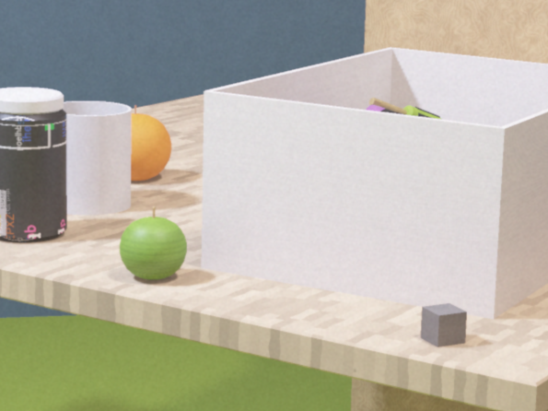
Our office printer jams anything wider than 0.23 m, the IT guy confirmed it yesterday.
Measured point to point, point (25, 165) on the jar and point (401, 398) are 1.55 m apart.
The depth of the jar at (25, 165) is 1.63 m.
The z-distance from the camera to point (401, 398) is 3.05 m.
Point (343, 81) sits 1.77 m from the camera.
